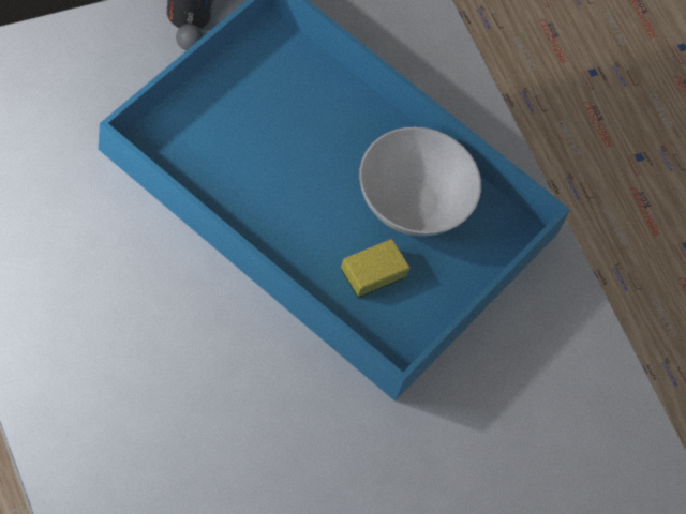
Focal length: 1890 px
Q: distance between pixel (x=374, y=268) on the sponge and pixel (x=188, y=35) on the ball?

Just about 0.49 meters.

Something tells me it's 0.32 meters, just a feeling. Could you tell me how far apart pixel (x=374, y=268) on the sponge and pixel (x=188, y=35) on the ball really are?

Roughly 0.49 meters.

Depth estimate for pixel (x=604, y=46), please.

It's roughly 3.9 meters from the lens.

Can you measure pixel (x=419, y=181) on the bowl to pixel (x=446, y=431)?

Straight line: 0.42 meters.

